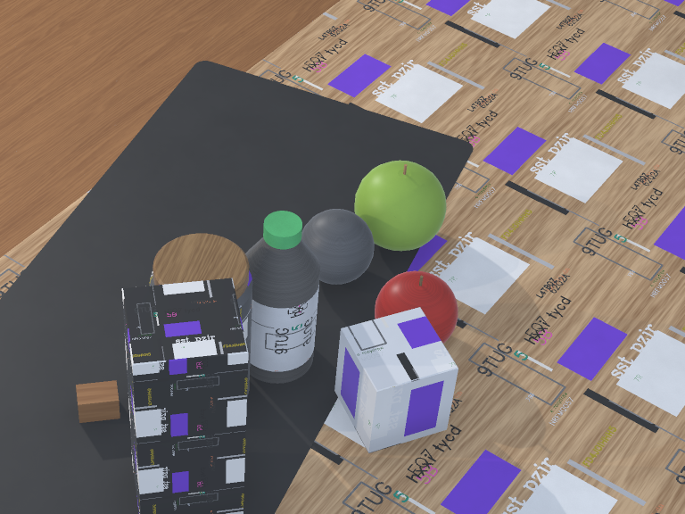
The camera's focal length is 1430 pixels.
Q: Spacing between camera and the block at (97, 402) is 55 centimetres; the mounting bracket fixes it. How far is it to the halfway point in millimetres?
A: Going by the figure you gave, it's 275 millimeters.
